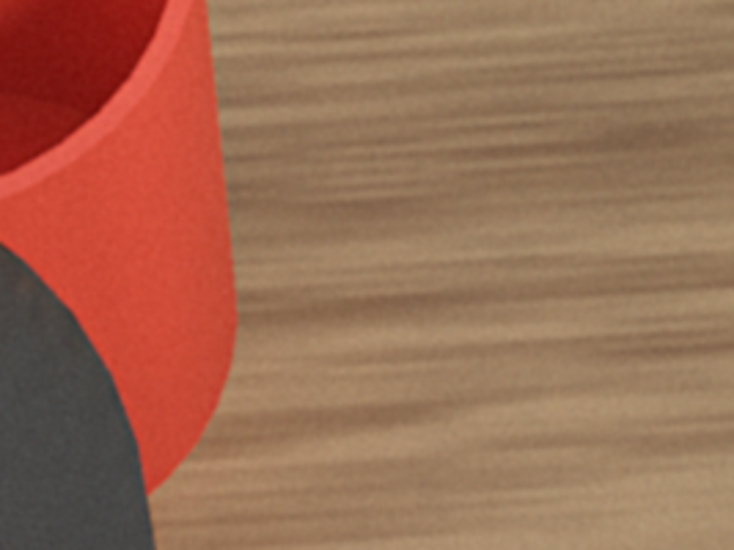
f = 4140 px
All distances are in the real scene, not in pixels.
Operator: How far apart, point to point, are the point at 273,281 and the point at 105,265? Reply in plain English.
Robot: Straight-line distance, the point at 273,281 to the point at 105,265: 8.6 centimeters.
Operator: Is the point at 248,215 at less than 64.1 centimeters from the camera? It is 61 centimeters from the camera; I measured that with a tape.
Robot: yes
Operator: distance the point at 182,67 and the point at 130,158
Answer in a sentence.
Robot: The point at 182,67 and the point at 130,158 are 1.3 centimeters apart.
